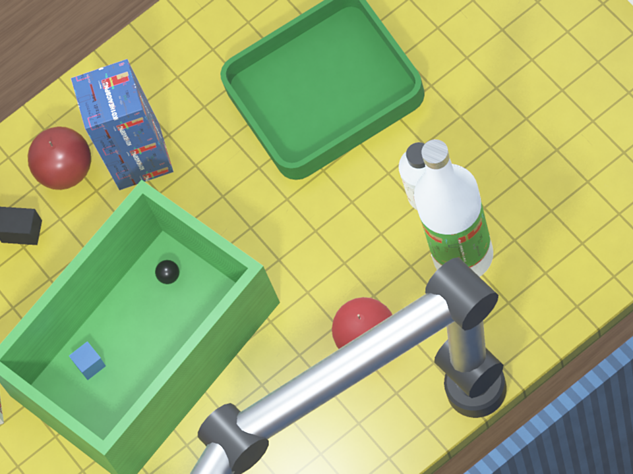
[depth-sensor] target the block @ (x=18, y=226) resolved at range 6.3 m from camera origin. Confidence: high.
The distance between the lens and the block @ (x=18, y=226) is 6.3 m.
